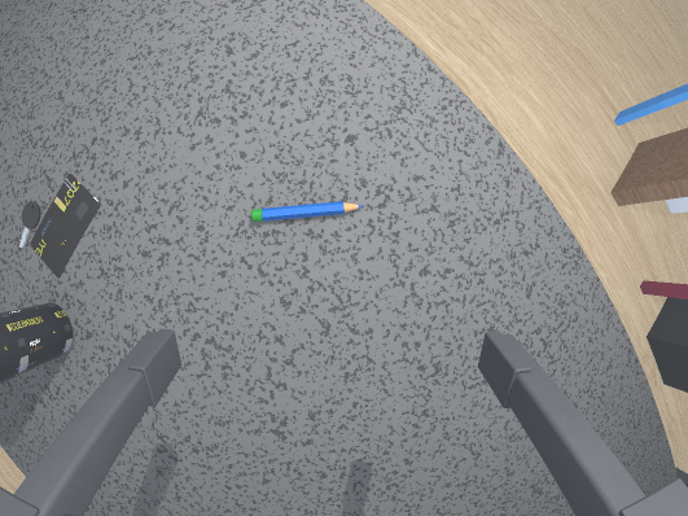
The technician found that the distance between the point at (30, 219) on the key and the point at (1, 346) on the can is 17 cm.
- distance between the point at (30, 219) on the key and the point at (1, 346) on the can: 17 cm.
